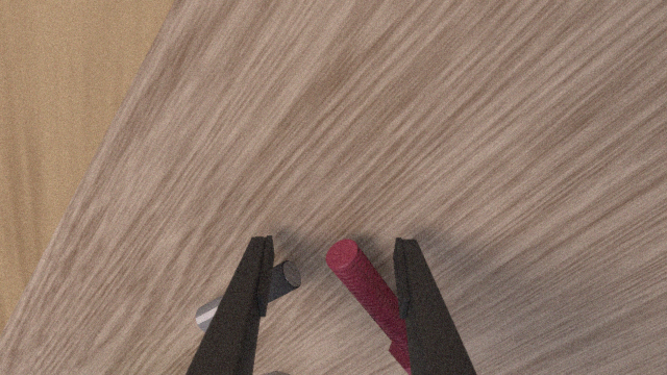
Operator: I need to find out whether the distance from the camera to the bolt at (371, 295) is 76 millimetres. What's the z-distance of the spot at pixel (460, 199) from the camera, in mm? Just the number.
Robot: 139
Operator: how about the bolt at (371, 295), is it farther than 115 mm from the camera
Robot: Yes.
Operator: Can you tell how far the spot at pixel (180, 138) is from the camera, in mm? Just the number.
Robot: 122
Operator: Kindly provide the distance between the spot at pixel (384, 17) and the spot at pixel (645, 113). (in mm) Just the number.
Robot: 79
